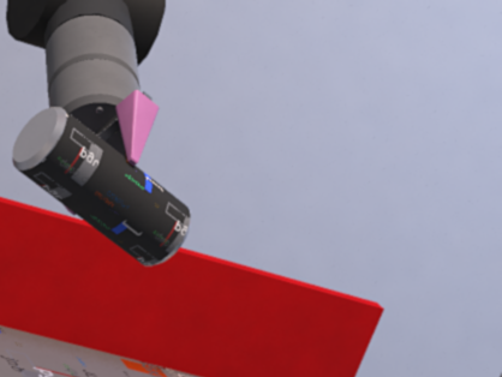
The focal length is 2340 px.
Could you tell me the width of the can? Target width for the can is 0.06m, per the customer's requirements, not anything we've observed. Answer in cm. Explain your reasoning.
Depth ~ 164.1 cm
Edge pixels: (79, 216), (124, 158)
Apparent span = sqrt((124 - 79)**2 + (216 - 158)**2) = 73 px
Physical span = depth * apparent span / focal length = 164.1 * 73 / 2340 = 5.1 cm
